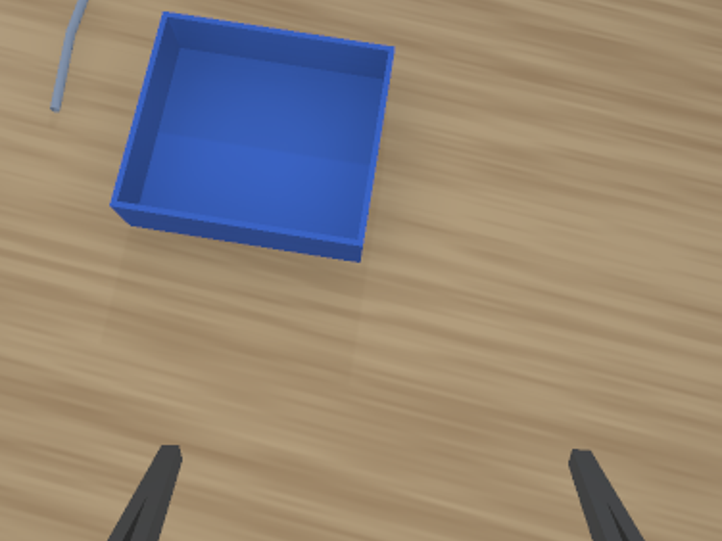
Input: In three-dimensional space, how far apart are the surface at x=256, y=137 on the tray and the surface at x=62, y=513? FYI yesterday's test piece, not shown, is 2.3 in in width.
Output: 7 in
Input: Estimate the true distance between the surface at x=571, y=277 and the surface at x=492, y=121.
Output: 3.2 in
